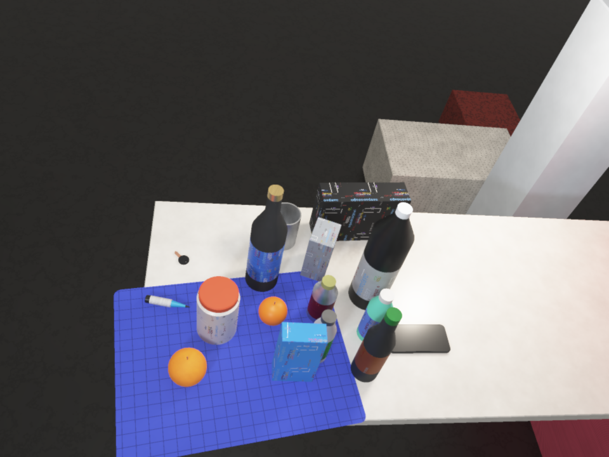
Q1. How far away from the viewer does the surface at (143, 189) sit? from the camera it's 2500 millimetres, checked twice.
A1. 2500 millimetres

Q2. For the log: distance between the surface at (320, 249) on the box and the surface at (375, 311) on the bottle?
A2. About 193 millimetres

